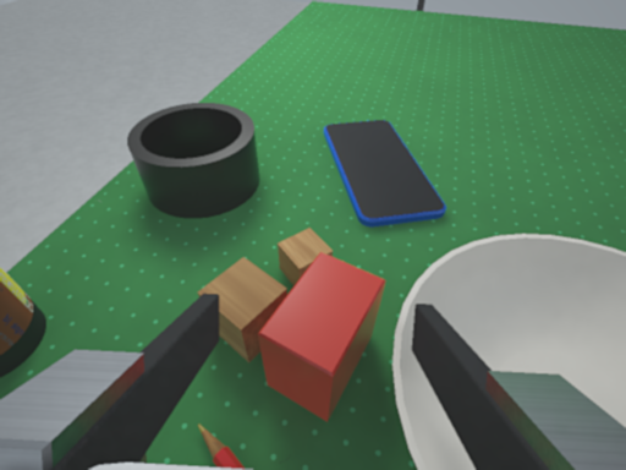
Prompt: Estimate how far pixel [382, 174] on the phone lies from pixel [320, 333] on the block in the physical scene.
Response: 19 centimetres

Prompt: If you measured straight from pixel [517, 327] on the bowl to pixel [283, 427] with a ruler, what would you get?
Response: 14.4 centimetres

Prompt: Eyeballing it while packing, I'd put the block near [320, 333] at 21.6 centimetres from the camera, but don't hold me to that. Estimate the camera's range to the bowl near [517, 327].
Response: 21.1 centimetres

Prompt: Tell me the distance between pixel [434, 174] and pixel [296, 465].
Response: 25.2 centimetres

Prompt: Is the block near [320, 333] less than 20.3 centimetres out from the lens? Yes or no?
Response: Yes

